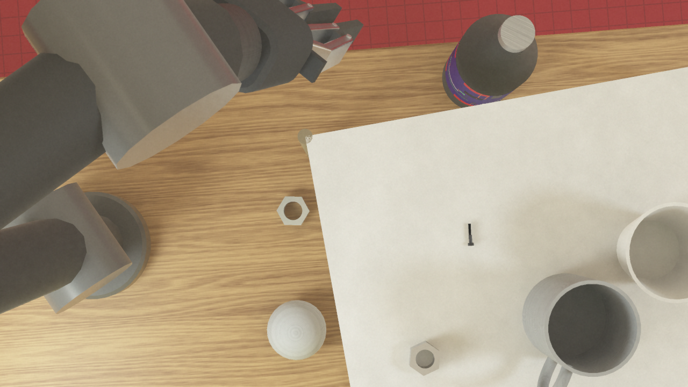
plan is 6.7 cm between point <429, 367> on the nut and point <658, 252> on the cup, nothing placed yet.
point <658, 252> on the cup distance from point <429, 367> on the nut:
22.7 cm
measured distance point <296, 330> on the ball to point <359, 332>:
21.4 cm
